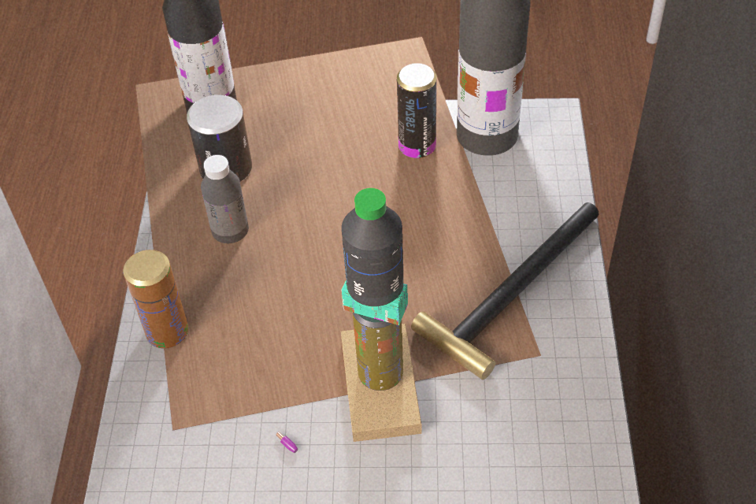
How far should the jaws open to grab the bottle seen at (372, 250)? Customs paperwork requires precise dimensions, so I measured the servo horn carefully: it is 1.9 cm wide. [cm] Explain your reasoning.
Depth ≈ 105.4 cm
Opposite edges: (343, 248), (402, 246)
Apparent size = √((402 - 343)² + (248 - 246)²) = 59 px
Focal length ≈ 1080 px
Actual size = depth × apparent size / focal length = 105.4 × 59 / 1080 = 5.8 cm
